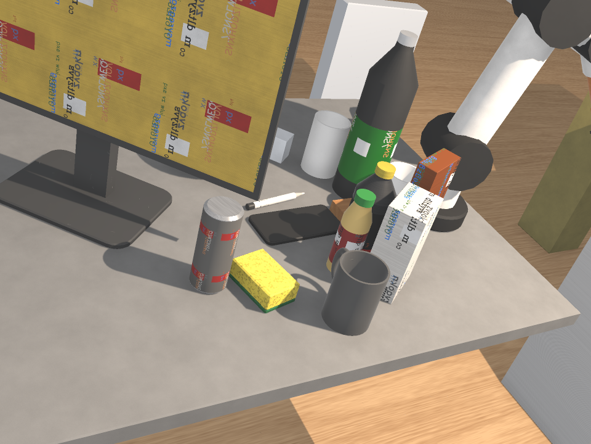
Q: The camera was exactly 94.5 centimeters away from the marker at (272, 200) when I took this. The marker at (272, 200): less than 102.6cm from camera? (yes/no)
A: Yes.
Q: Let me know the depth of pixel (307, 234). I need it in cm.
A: 90.2cm.
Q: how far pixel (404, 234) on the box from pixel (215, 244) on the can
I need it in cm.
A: 22.4cm.
